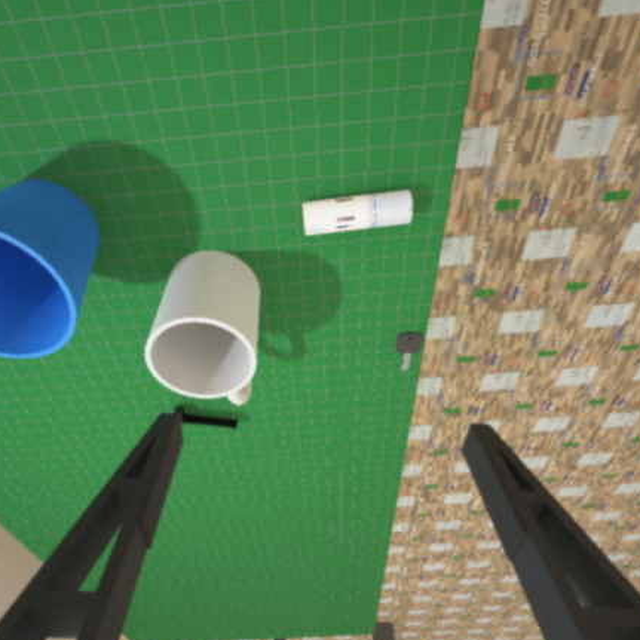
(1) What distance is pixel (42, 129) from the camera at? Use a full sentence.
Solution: The z-distance from the camera to pixel (42, 129) is 25.9 cm.
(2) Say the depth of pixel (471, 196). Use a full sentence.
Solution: The depth of pixel (471, 196) is 95.9 cm.
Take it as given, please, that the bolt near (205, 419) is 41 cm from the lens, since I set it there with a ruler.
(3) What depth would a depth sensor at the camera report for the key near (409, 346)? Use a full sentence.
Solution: The key near (409, 346) is at a depth of 38.6 cm.
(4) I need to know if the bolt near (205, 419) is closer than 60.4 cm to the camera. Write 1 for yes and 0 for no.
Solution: 1
